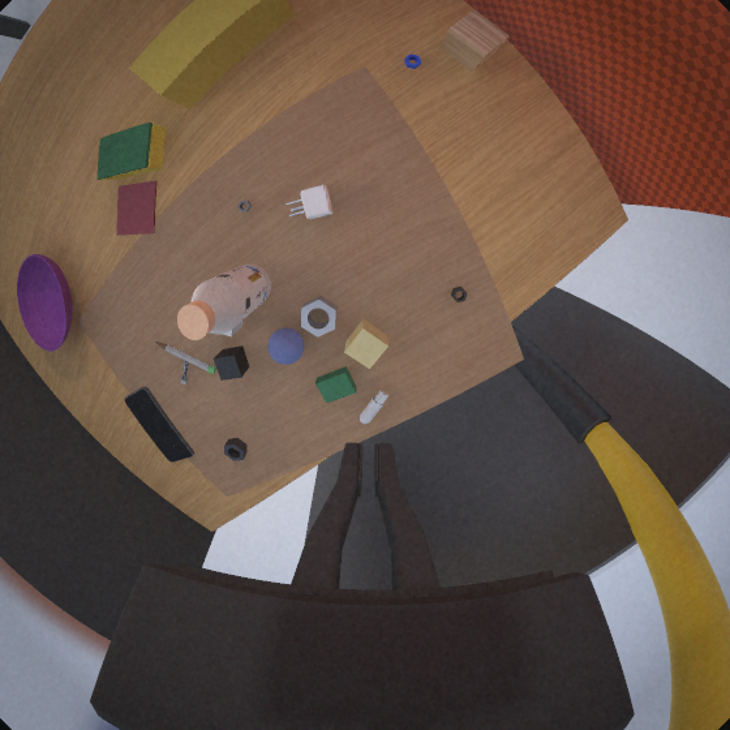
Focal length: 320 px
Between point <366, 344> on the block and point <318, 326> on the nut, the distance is 6 cm.
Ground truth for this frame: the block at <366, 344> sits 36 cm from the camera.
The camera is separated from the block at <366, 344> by 36 cm.
